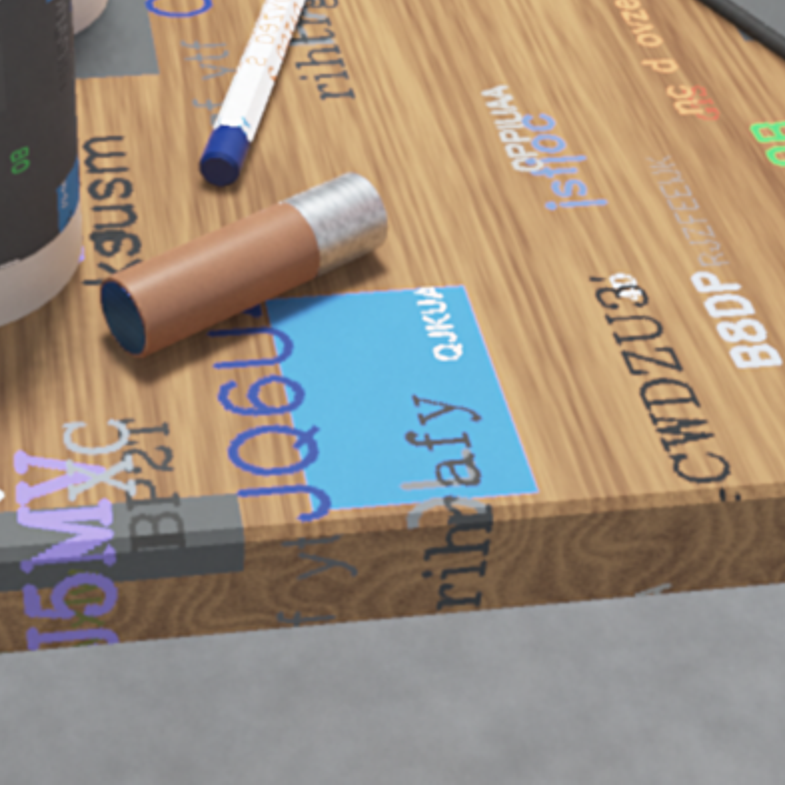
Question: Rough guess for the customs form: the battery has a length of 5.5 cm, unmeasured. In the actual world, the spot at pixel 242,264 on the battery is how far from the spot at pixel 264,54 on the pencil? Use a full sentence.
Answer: Measured point to point, the spot at pixel 242,264 on the battery and the spot at pixel 264,54 on the pencil are 9.4 cm apart.

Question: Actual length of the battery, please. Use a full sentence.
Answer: The true length of the battery, not its pixel size, is 6.7 cm.

